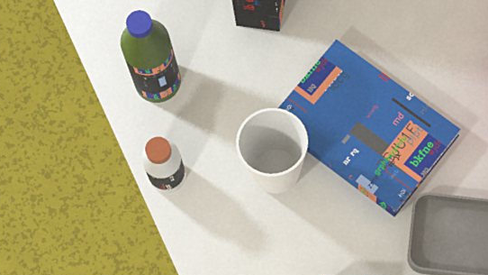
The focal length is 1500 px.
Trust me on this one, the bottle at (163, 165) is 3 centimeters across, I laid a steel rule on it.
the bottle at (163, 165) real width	3 centimeters
